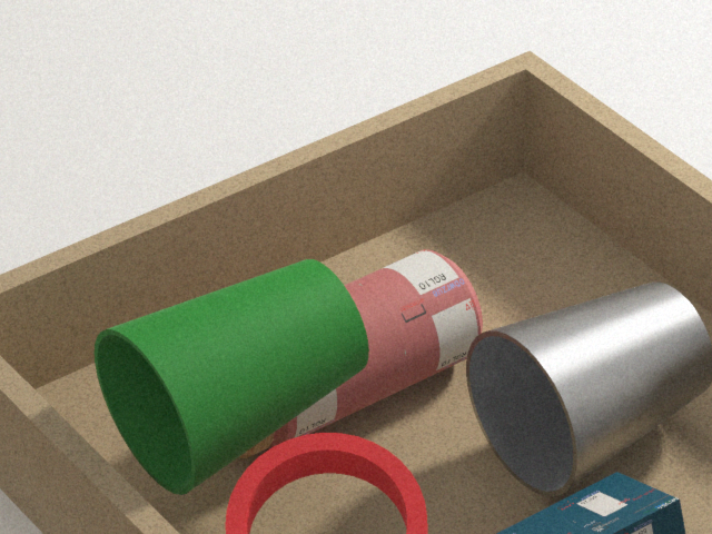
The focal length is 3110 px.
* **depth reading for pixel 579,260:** 1.75 m
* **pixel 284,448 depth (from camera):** 1.47 m
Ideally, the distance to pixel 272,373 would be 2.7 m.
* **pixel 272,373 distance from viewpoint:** 1.51 m
